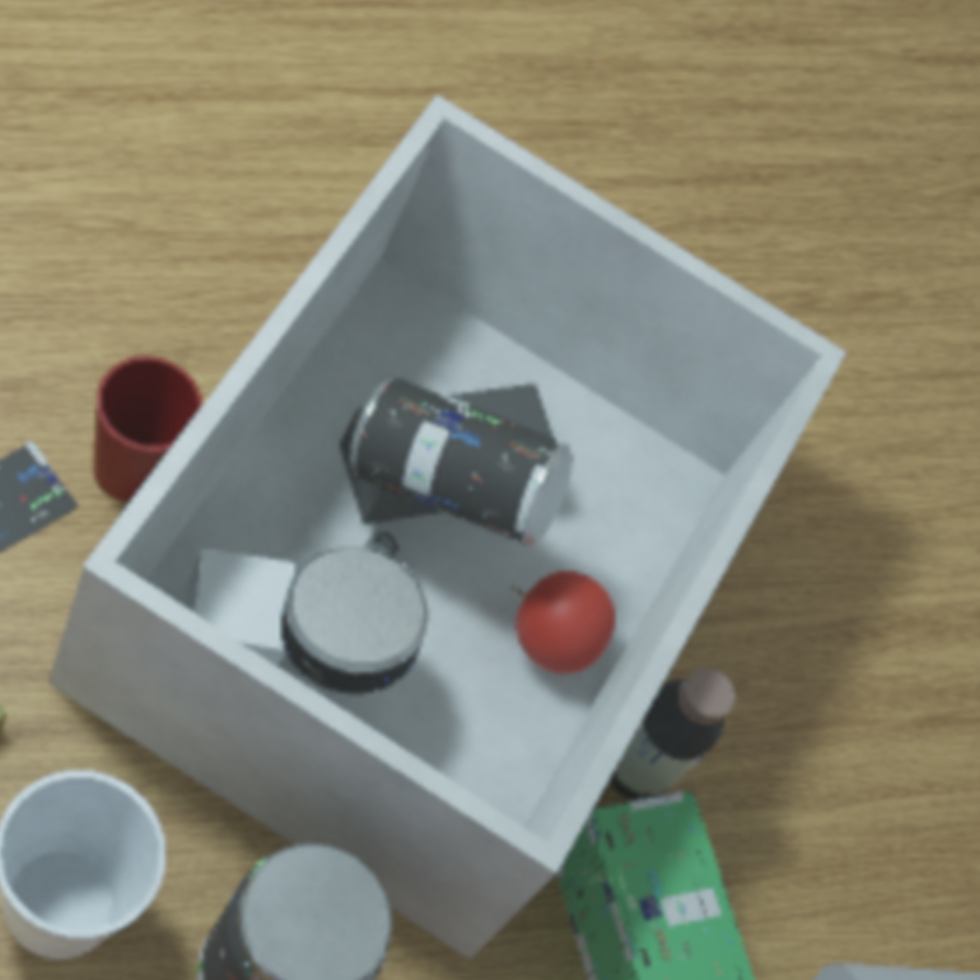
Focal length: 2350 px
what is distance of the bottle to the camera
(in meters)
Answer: I'd say 1.38 metres.
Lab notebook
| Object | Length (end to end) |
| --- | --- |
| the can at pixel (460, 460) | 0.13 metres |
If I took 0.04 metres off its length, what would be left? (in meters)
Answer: That would be 0.09 metres.
